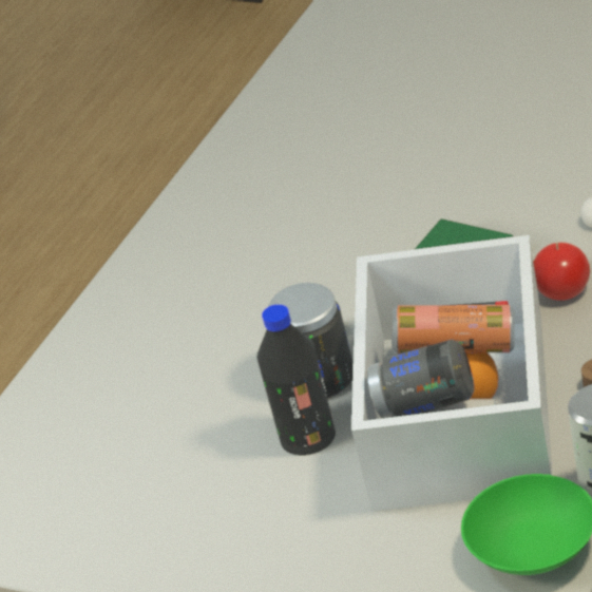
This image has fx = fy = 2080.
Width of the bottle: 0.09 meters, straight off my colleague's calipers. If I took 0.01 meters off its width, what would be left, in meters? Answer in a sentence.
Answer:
It works out to 0.08 meters.
